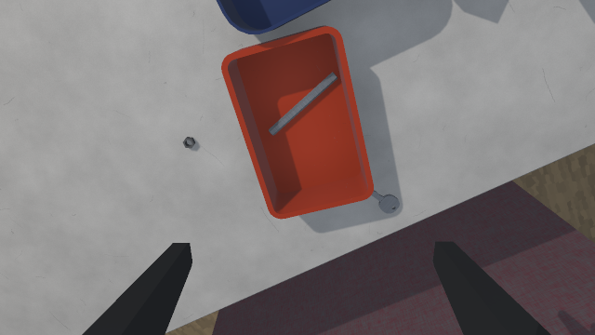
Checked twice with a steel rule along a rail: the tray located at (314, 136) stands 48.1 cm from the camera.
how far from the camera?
48.1 cm.
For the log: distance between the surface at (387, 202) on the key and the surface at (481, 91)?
Approx. 18.6 cm.
